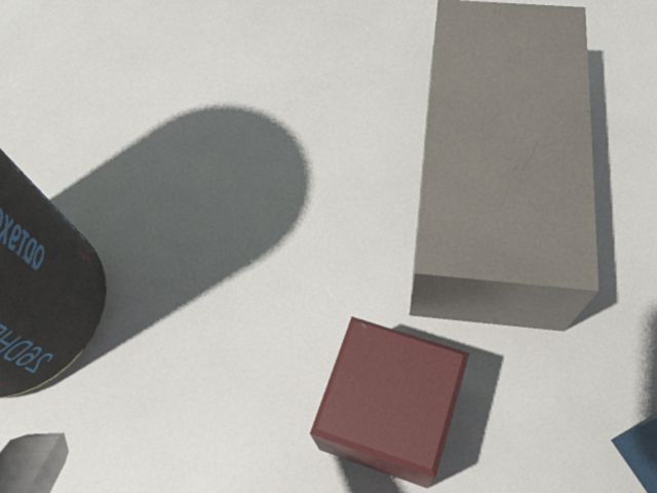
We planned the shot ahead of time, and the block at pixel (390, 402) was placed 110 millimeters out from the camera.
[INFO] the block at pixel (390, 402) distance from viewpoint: 110 millimeters.
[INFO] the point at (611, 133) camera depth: 156 millimeters.
